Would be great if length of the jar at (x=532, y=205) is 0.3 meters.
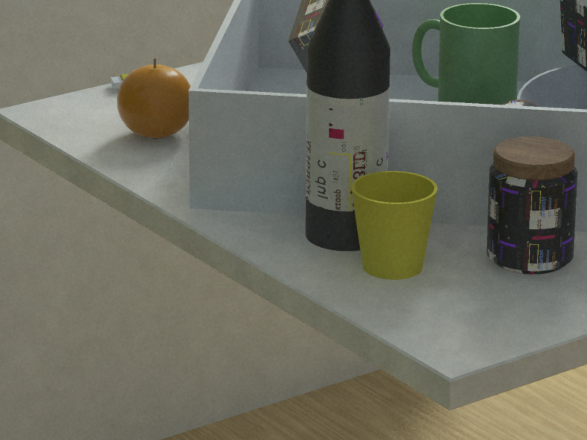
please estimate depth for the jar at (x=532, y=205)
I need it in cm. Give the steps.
Real size: about 12.5 cm
Edges: (529, 274), (534, 137)
Size in pixels = sqrt((534 - 529)^2 + (274 - 137)^2) = 137 px
Focal length: about 2690 px
Depth = focal length * real size / size in pixels = 2690 * 12.5 / 137 = 245.4 cm
